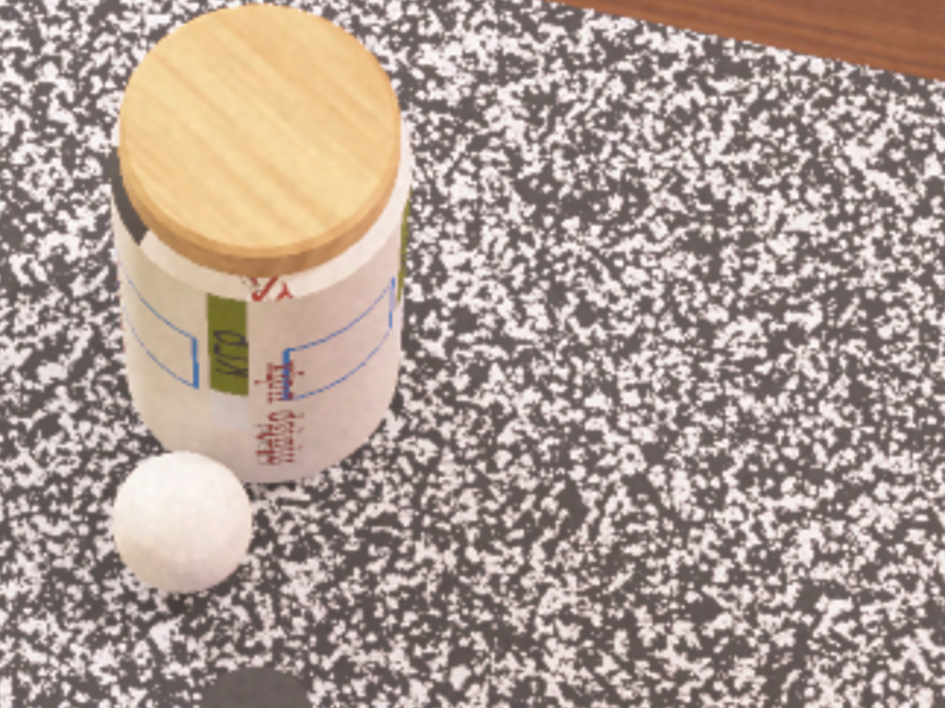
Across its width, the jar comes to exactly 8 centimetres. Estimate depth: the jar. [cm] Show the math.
Physical span ≈ 8.0 cm (given)
Endpoints: (115, 244), (405, 244)
Span in the image = 405 − 115 = 290 px
Focal length ≈ 3890 px
Distance = focal length × physical span ÷ span in the image = 3890 × 8.0 ÷ 290 = 107.3 cm
